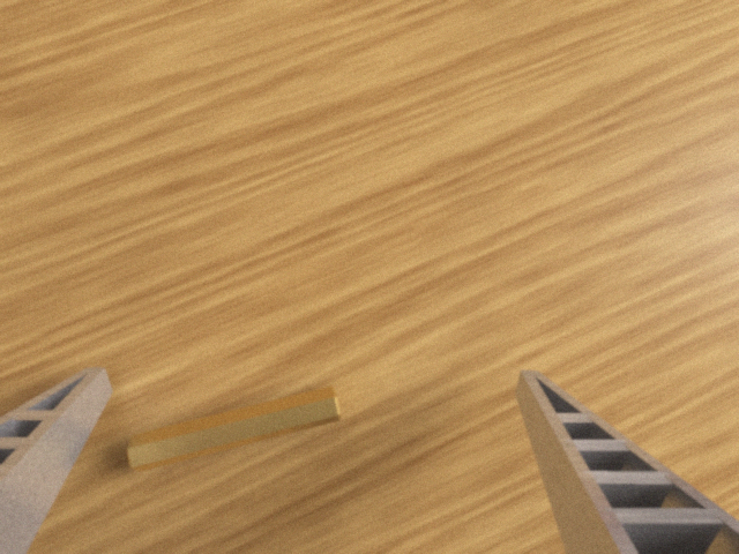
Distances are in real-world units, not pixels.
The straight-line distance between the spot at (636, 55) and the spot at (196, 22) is 11.4cm.
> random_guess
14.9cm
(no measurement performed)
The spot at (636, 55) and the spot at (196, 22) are 11.4cm apart.
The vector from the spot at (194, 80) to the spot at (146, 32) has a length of 1.6cm.
